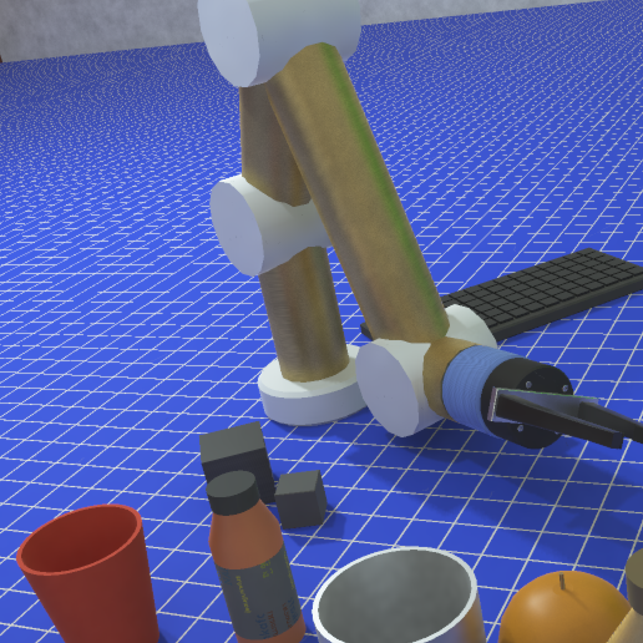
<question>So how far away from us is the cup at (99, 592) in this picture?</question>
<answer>approx. 633 millimeters</answer>
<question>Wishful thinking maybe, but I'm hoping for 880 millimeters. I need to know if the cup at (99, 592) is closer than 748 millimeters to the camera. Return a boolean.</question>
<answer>true</answer>
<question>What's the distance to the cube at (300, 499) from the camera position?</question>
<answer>approx. 779 millimeters</answer>
